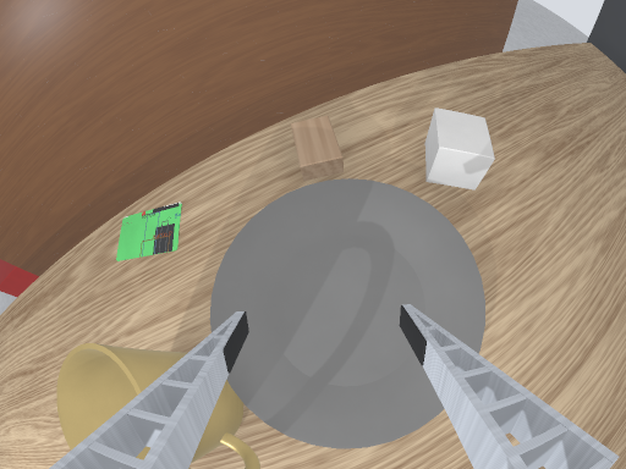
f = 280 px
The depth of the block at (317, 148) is 235 millimeters.
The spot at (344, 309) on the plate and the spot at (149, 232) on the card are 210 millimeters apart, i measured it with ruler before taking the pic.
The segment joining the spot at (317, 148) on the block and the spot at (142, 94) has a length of 434 millimeters.
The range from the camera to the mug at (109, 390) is 132 millimeters.
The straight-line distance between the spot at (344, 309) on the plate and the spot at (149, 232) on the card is 210 millimeters.
